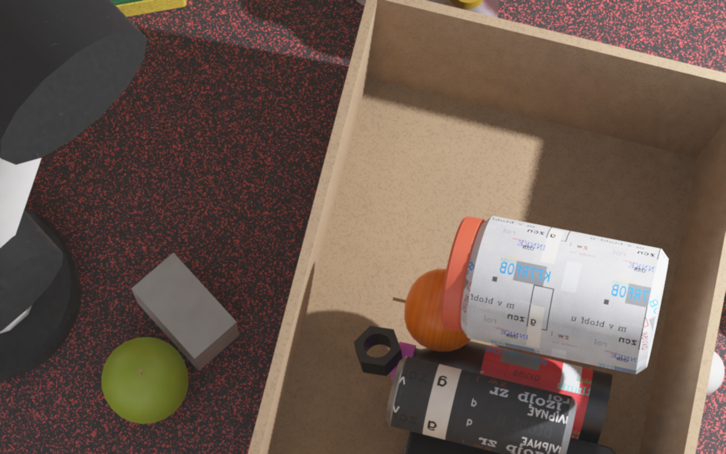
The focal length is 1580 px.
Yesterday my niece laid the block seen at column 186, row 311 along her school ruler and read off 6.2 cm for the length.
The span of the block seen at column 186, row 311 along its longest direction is 6.2 cm.
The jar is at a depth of 78.6 cm.
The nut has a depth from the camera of 88.3 cm.
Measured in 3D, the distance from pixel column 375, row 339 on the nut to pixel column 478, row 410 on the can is 8.2 cm.
